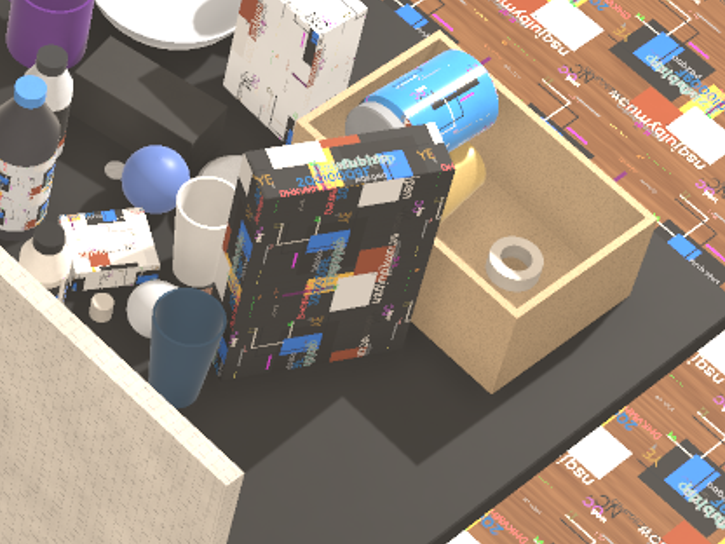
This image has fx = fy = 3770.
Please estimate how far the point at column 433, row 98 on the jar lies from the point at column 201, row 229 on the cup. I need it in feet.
approximately 0.9 ft
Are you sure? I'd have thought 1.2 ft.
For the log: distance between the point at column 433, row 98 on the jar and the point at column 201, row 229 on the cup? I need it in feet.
approximately 0.9 ft
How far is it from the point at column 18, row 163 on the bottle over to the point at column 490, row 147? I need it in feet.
approximately 1.6 ft
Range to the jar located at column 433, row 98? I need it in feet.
approximately 11.9 ft
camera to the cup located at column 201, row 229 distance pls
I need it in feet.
approximately 11.7 ft
